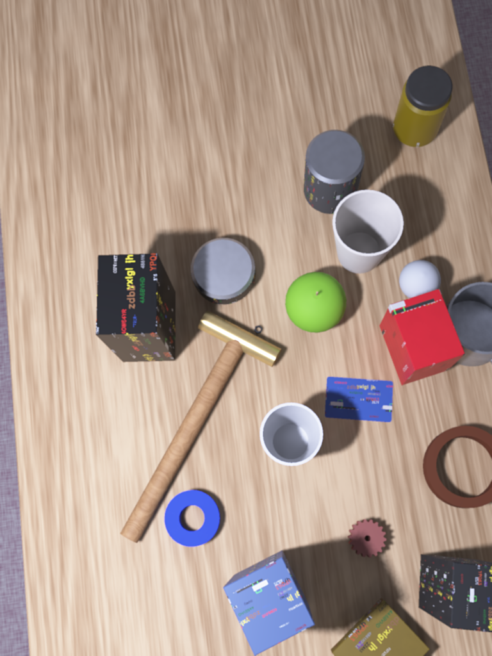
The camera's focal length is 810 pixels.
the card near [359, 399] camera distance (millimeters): 1049
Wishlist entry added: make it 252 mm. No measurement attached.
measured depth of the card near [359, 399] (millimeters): 1049
